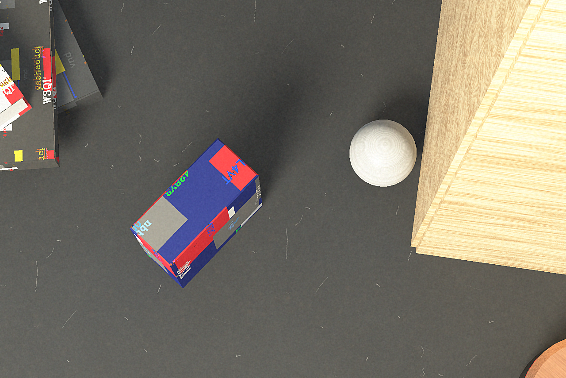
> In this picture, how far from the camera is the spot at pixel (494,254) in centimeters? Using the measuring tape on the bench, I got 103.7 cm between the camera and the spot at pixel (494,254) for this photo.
103.7
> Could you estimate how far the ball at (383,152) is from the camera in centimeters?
104.5
